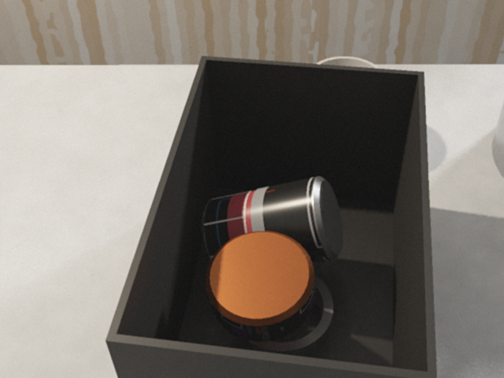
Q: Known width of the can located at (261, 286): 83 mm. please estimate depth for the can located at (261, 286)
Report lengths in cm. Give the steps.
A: Physical size = 8.3 cm (given)
Edges: (208, 293), (314, 278)
Size in the image = √((314 - 208)² + (293 - 278)²) = 107 px
Focal length ≈ 680 px
Depth = focal length · physical size / size in the image = 680 · 8.3 / 107 = 52.7 cm
